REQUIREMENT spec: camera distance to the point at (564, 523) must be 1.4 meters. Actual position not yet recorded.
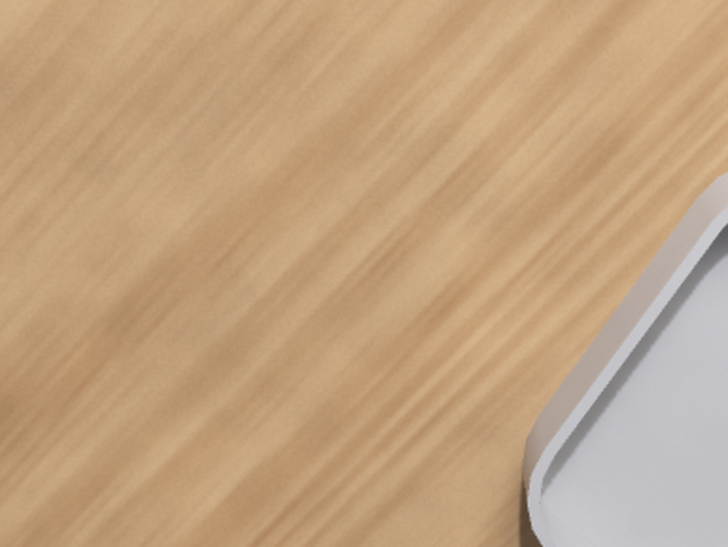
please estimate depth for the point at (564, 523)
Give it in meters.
0.374 meters from the camera.

